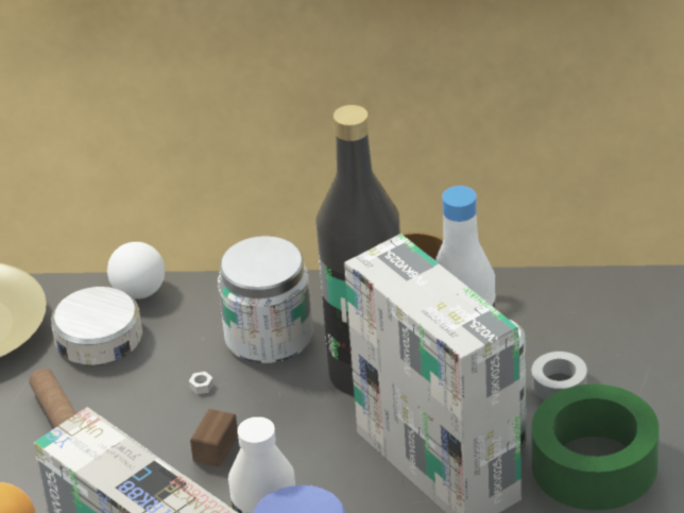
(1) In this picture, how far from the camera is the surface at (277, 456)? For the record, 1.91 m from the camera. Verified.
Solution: 1.91 m
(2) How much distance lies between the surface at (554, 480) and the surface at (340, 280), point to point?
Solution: About 0.27 m
